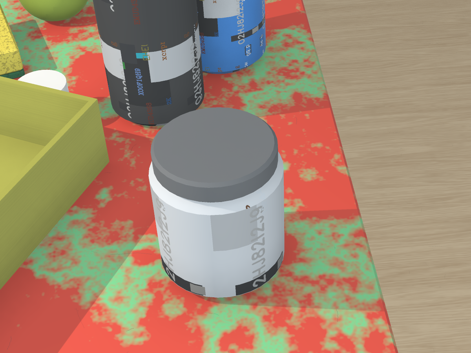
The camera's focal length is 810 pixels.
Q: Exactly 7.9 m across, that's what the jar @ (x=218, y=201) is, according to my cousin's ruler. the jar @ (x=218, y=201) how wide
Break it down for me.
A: 7.9 m can't be right, so I'll go by the picture.
Distance ≈ 48.6 cm
Endpoints: (154, 212), (283, 192)
Size in the image = √((283 - 154)² + (212 - 192)²) = 131 px
Real size = distance · size in the image / focal length = 48.6 · 131 / 810 = 7.9 cm
